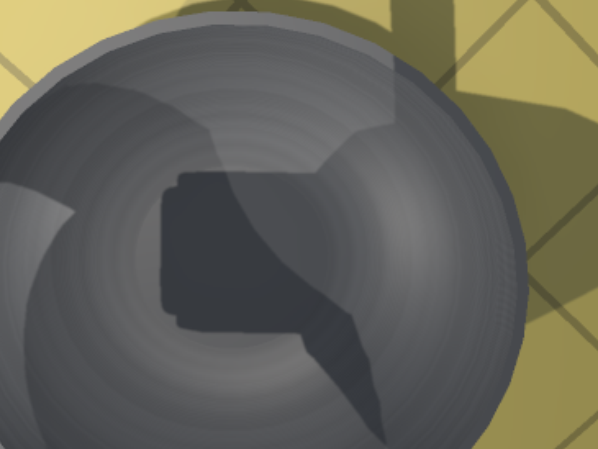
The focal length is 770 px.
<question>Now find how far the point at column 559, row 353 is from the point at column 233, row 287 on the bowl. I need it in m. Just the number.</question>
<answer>0.109</answer>
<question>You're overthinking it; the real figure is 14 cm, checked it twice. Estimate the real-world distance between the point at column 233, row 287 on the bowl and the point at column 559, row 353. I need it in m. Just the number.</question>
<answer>0.14</answer>
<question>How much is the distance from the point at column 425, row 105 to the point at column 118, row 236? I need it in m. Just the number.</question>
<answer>0.126</answer>
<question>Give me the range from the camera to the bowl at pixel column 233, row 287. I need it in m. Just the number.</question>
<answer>0.304</answer>
